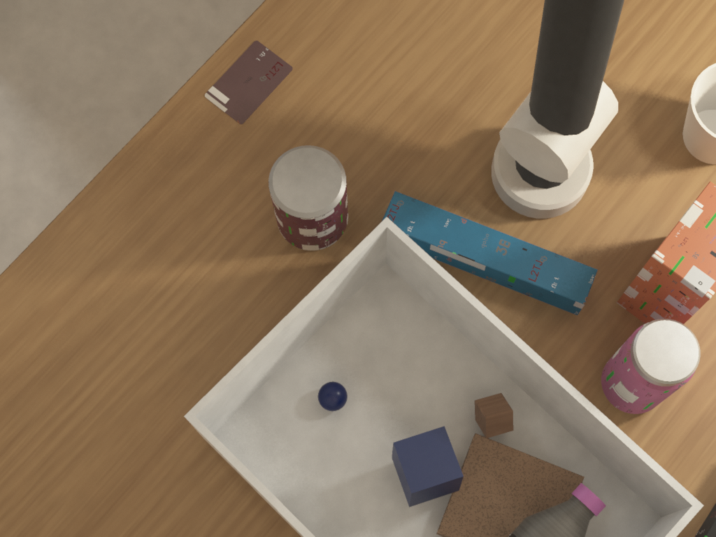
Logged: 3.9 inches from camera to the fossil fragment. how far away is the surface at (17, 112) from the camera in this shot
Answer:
about 79.6 inches
